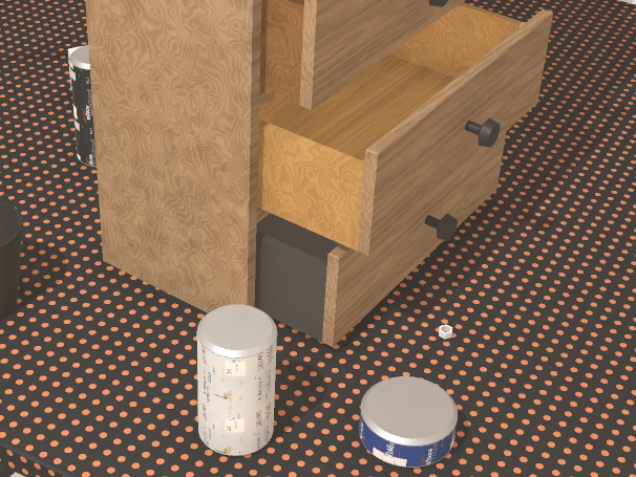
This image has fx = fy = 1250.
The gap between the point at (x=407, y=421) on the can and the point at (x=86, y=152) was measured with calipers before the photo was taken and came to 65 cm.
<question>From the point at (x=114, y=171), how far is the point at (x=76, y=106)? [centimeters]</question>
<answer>25</answer>
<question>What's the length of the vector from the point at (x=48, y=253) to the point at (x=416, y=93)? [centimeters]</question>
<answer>50</answer>
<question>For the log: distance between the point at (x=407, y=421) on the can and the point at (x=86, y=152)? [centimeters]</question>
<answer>65</answer>
